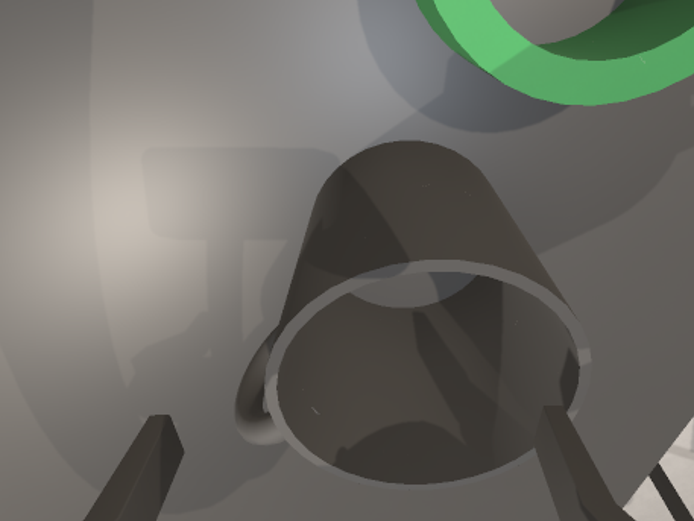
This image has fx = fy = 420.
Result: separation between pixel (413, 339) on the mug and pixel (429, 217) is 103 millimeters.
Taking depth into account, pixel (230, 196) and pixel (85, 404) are 179 millimeters apart.
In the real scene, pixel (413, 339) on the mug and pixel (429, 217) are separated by 103 millimeters, point to point.
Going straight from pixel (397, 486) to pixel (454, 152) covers 133 millimeters.
